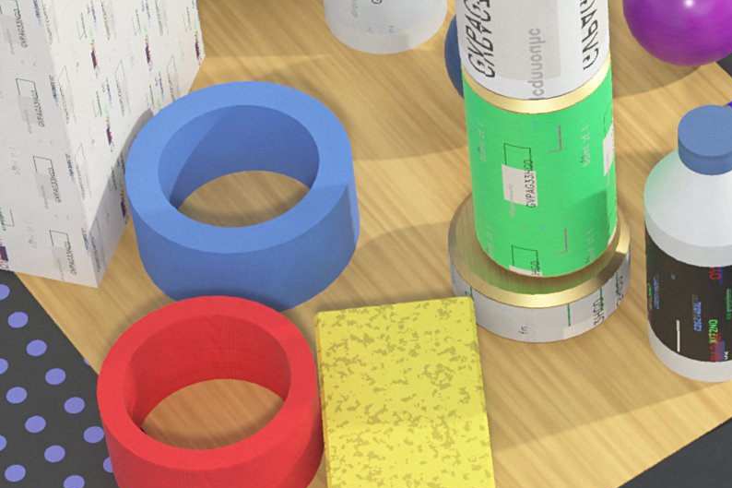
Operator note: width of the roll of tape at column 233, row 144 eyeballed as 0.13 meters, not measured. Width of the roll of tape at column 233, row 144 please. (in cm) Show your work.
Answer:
Depth ≈ 172.1 cm
Endpoints: (131, 212), (355, 185)
Apparent span = √((355 − 131)² + (212 − 185)²) = 226 px
Focal length ≈ 3690 px
Real span = depth × apparent span / focal length = 172.1 × 226 / 3690 = 10.5 cm
